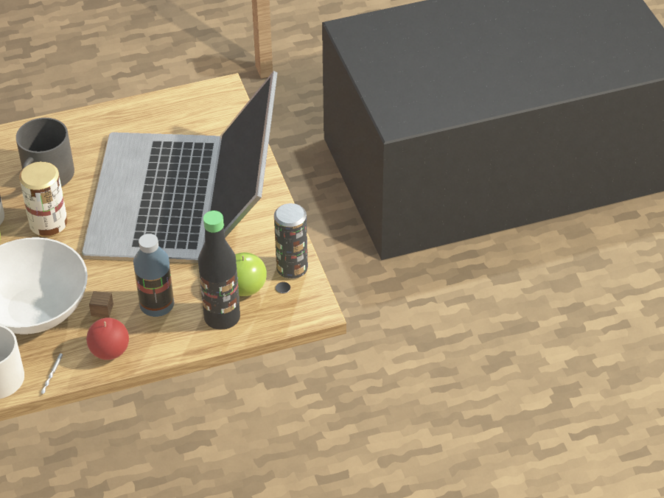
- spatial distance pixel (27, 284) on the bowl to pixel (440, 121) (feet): 4.2
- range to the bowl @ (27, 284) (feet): 8.6
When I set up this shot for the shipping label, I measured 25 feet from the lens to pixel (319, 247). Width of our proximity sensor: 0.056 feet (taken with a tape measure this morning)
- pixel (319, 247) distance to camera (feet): 25
